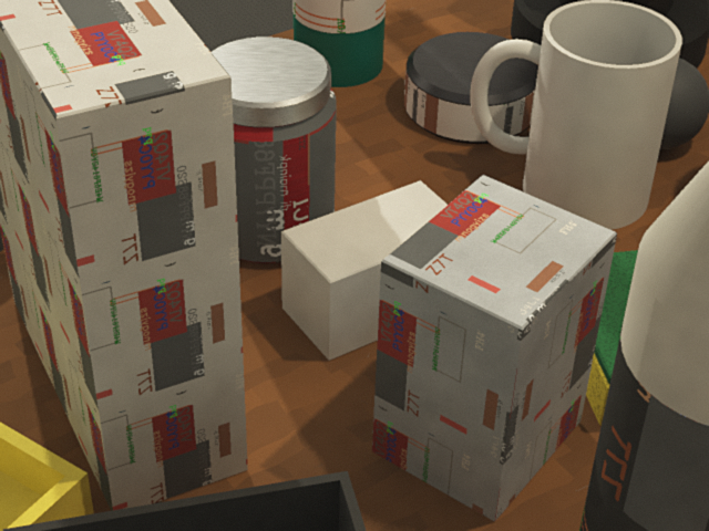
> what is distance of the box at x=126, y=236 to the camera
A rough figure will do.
The z-distance from the camera to the box at x=126, y=236 is 48 centimetres.
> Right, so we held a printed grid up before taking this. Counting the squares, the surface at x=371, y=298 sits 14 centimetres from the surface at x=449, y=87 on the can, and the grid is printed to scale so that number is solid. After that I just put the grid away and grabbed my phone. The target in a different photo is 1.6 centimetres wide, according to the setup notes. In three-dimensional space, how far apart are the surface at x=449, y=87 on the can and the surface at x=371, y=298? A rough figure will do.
Measured in 3D, the distance from the surface at x=449, y=87 on the can to the surface at x=371, y=298 is 14 centimetres.
